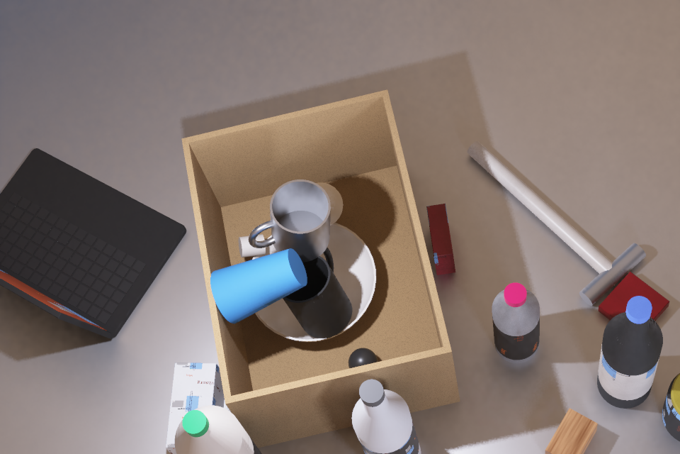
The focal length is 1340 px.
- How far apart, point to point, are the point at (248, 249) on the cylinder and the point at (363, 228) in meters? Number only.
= 0.19
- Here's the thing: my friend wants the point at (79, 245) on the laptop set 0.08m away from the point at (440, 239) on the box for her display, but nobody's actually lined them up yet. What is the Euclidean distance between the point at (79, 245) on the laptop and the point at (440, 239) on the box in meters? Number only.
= 0.57
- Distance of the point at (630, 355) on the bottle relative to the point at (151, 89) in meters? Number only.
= 0.93
